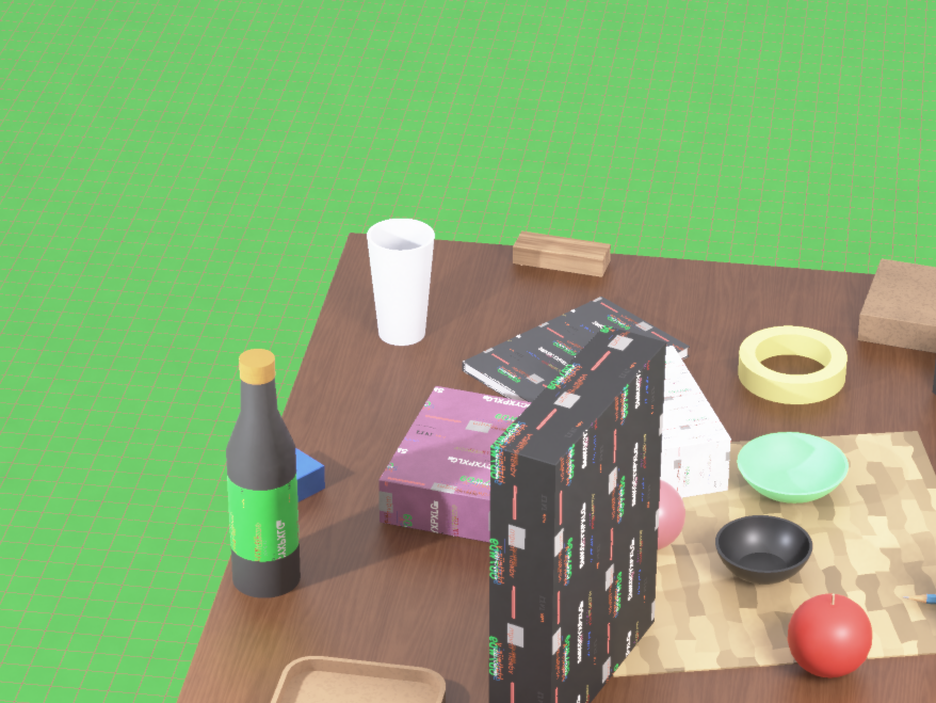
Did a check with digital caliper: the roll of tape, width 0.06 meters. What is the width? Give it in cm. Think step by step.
Real size ≈ 6.0 cm (given)
There's nothing to calculate: the width is 6.0 cm.
